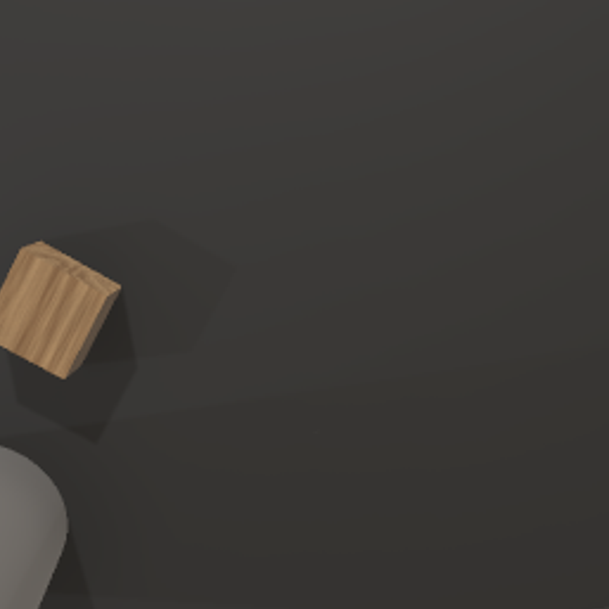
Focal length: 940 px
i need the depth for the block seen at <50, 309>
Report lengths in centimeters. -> 34.6 cm
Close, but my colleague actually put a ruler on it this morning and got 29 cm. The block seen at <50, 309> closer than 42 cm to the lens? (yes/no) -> yes
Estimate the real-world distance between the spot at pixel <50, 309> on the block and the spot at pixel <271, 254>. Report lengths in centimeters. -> 6.6 cm
